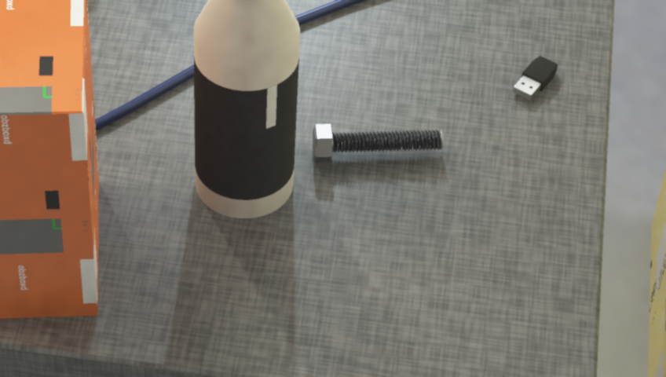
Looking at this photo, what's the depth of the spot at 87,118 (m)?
About 0.928 m.
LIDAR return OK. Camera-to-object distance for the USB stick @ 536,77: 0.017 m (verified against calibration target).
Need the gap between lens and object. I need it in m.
About 1.121 m, going by the photo. Is 0.017 m a typo?
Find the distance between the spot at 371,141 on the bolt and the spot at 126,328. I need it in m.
It's about 0.181 m.
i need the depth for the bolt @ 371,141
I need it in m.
About 1.074 m.
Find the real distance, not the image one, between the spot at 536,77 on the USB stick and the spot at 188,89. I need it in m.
Straight line: 0.202 m.
